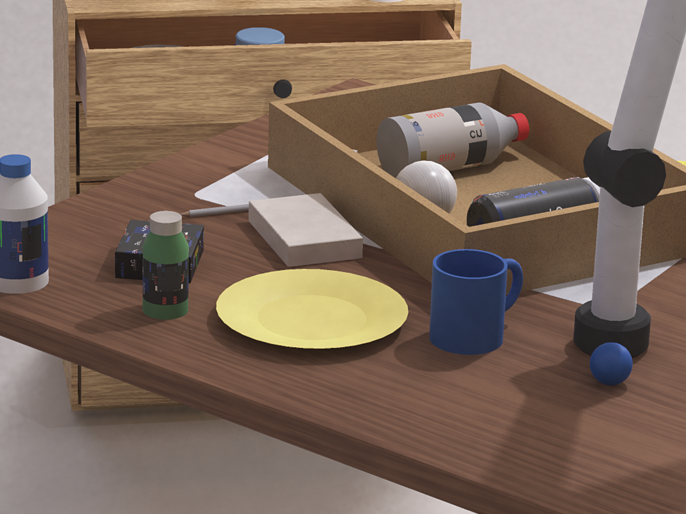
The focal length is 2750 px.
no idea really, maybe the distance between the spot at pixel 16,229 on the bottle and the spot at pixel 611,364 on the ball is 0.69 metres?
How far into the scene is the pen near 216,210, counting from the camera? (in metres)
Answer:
Somewhere near 2.85 metres.
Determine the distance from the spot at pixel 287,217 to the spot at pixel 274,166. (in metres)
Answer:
My estimate is 0.19 metres.
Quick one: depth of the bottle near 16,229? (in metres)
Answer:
Somewhere near 2.63 metres.
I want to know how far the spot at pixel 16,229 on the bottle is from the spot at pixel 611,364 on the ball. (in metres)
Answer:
The distance is about 0.59 metres.
